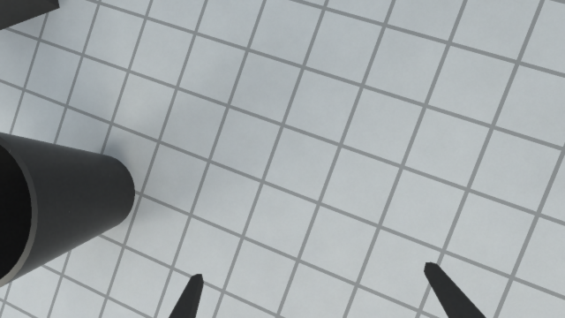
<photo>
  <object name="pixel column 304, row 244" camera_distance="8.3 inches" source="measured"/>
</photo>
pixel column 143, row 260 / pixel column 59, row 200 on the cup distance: 3.7 inches
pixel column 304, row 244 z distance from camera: 8.3 inches
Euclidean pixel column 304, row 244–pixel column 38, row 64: 10 inches
